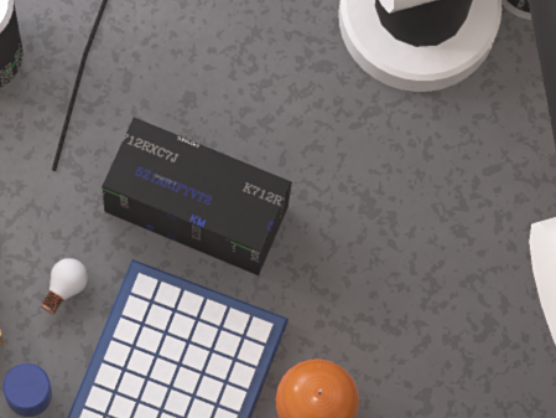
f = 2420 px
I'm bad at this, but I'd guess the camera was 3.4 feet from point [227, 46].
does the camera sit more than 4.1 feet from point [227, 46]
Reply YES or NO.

YES

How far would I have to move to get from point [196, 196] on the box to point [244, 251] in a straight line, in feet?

about 0.2 feet

